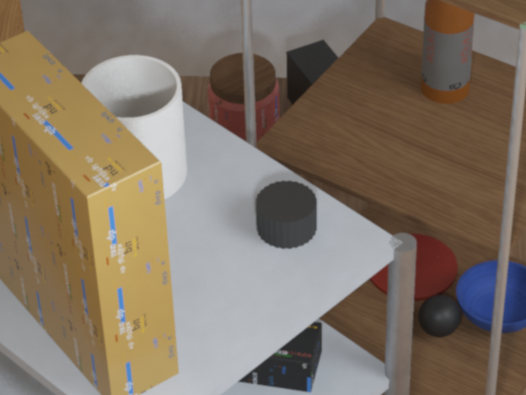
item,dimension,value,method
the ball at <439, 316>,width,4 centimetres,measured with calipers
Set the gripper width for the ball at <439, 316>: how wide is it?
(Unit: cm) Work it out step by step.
Real span ≈ 4.0 cm (given)
Answer: 4.0 cm
